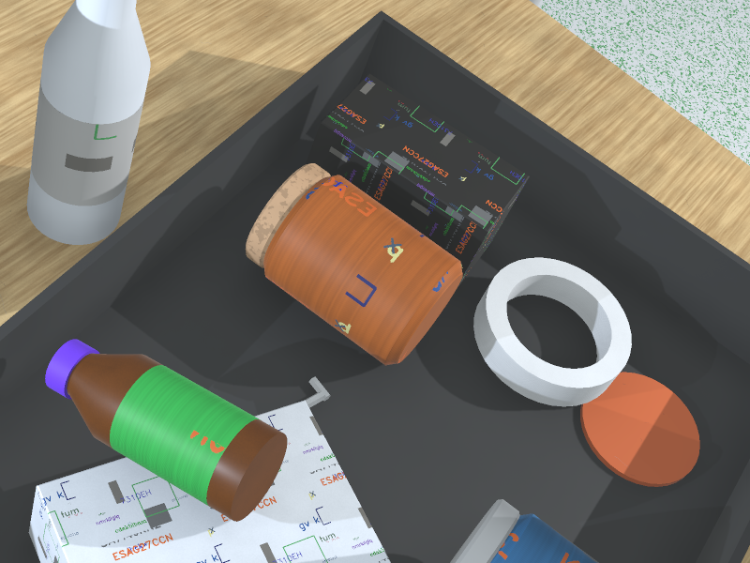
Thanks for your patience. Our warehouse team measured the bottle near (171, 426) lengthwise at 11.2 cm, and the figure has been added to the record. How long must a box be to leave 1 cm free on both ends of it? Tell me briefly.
That would be 13.2 cm.
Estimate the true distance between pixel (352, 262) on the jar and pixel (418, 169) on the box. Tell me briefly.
7.8 cm
